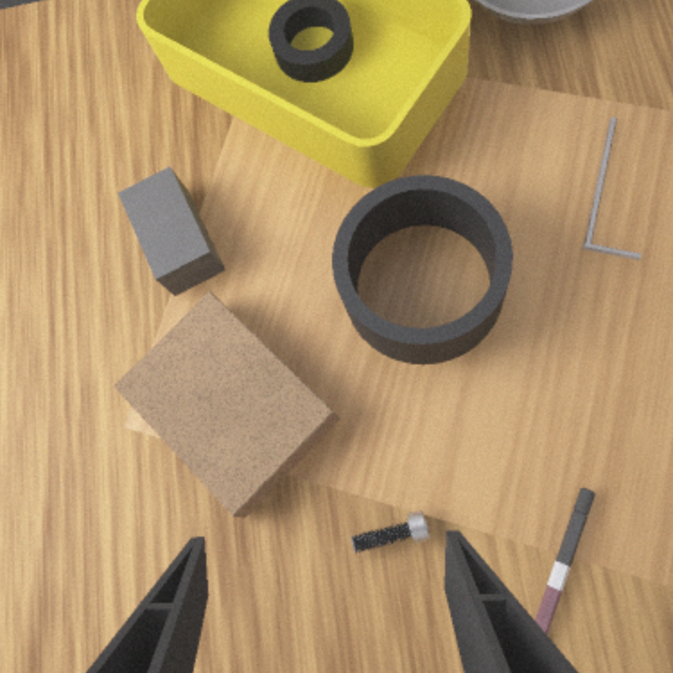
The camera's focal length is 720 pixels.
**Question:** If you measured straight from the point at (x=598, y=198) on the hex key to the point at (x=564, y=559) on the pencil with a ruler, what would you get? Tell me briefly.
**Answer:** Straight line: 199 mm.

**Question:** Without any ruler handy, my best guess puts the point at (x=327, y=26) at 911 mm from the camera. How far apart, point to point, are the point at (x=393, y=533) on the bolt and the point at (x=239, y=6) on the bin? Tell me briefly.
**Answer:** Approximately 352 mm.

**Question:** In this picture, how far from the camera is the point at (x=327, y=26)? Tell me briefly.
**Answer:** Maybe 460 mm.

